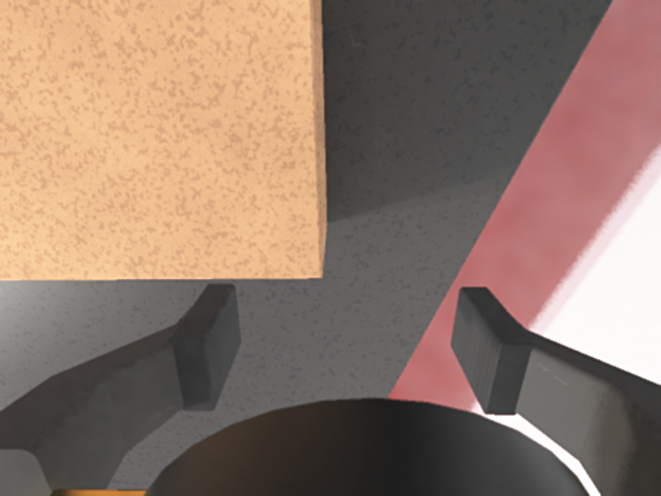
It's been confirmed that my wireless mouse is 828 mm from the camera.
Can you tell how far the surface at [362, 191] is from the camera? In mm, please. Approx. 178 millimeters
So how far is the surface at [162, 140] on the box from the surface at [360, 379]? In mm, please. Approx. 184 millimeters
